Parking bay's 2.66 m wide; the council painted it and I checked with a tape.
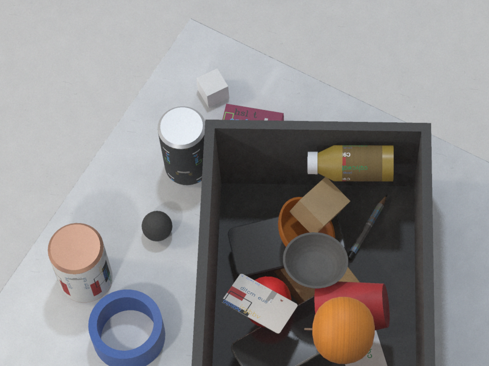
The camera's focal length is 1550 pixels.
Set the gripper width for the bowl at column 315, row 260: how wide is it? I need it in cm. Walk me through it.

Distance from the camera ~ 200.9 cm
Edges: (283, 260), (347, 260)
Size in pixels = 347 - 283 = 64 px
Real size = distance from the camera * size in pixels / focal length = 200.9 * 64 / 1550 = 8.3 cm
